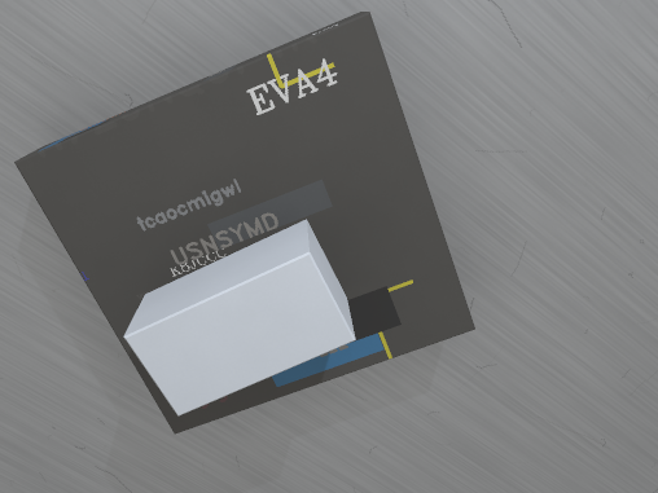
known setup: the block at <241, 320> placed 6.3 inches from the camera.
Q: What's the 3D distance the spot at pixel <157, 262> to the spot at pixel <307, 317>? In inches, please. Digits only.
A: 2.1
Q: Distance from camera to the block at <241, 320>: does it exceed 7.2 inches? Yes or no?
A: no
